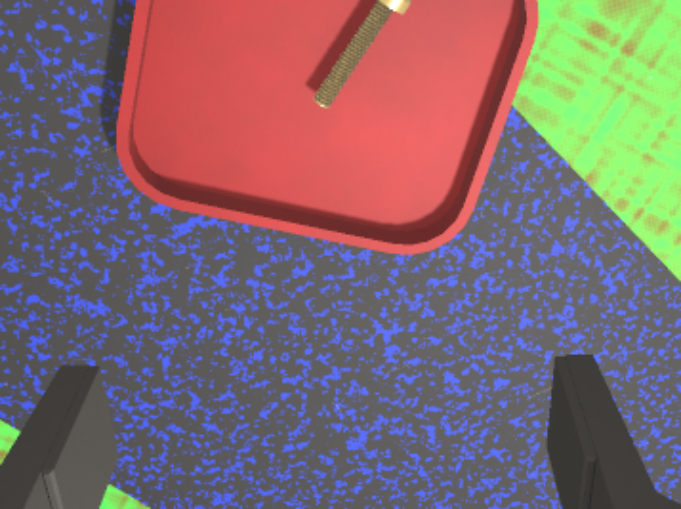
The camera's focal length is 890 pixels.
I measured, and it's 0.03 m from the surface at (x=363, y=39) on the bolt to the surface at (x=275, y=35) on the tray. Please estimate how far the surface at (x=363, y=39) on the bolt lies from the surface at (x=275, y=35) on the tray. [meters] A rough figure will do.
0.03 m

